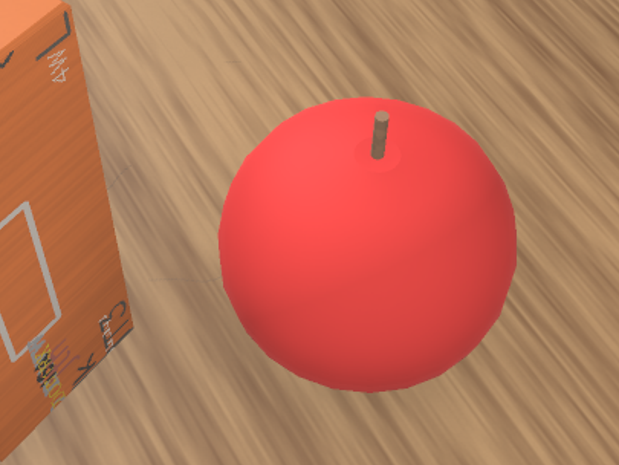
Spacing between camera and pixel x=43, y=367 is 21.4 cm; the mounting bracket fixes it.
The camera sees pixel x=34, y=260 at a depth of 19.2 cm.
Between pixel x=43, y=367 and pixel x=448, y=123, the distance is 9.3 cm.
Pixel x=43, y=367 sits 21.4 cm from the camera.
